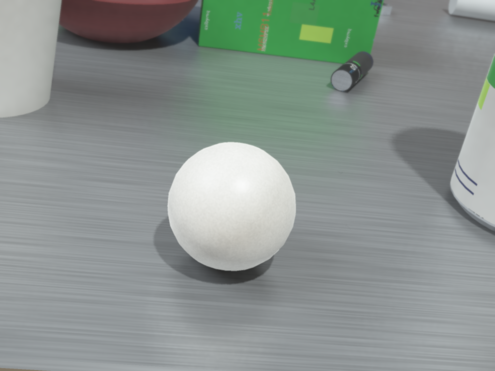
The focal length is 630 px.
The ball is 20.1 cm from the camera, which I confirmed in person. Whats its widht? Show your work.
Depth ≈ 20.1 cm, as given
Edges: (186, 251), (277, 161)
Size in pixels = sqrt((277 - 186)^2 + (251 - 161)^2) = 128 px
Actual size = depth * size in pixels / focal length = 20.1 * 128 / 630 = 4.1 cm
